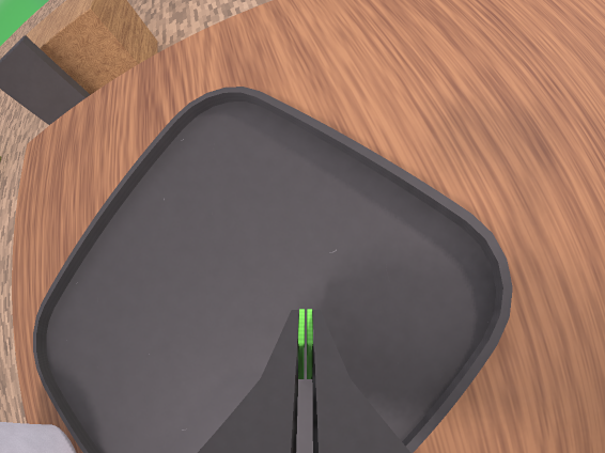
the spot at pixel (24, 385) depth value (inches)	7
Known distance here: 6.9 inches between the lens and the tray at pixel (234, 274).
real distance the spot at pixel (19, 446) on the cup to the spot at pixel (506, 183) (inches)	13.5
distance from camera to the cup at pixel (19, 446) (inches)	4.7
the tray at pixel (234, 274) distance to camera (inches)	6.9
